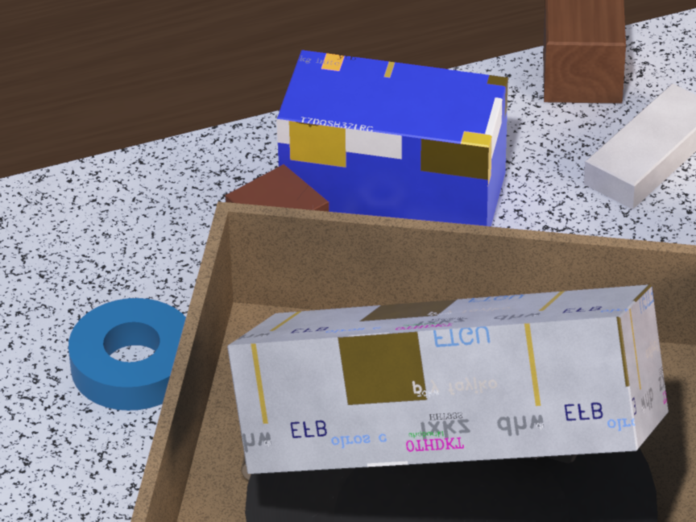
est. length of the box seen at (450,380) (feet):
0.7
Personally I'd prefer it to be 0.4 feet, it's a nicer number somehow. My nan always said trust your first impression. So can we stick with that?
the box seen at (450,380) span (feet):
0.7
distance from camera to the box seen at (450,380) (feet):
4.8
